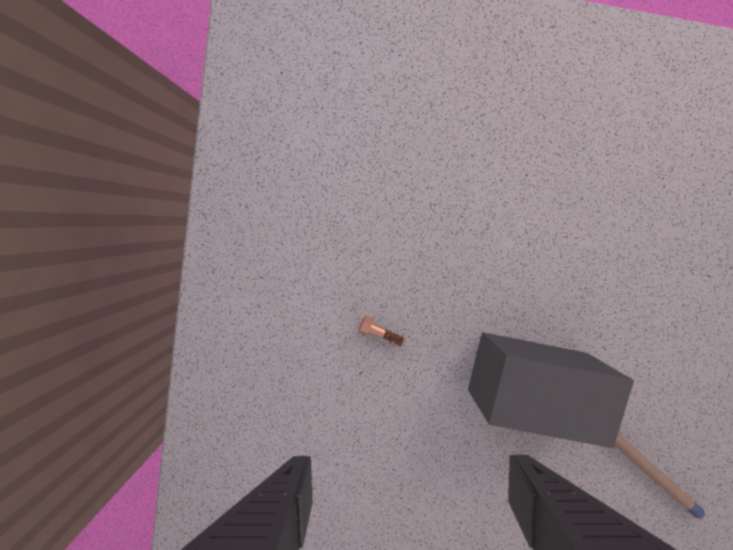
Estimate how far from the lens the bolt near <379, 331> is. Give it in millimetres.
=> 290
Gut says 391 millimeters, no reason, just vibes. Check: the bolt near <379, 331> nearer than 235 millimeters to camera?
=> No.
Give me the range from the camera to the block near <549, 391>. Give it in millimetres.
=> 251
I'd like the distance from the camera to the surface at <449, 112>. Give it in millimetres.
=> 279
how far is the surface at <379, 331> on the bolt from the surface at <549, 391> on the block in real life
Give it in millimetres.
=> 117
